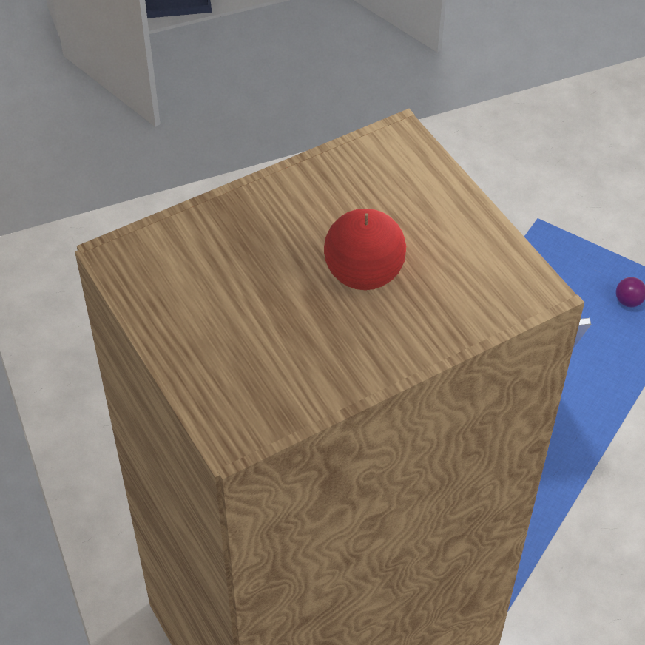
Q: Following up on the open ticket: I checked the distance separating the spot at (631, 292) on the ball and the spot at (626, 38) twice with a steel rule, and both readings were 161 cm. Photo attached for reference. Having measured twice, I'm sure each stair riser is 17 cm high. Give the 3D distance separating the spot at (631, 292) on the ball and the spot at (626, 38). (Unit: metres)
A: I get 1.61 m.
